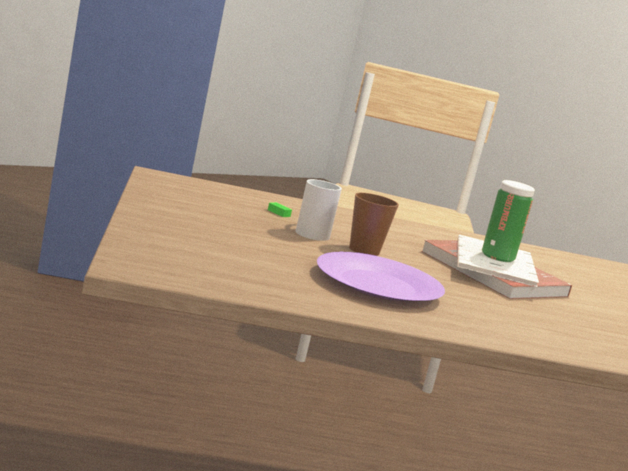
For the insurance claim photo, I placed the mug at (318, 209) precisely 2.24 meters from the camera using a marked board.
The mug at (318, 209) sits 2.24 meters from the camera.
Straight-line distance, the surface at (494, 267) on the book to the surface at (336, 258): 0.38 meters.
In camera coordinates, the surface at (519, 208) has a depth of 2.24 meters.
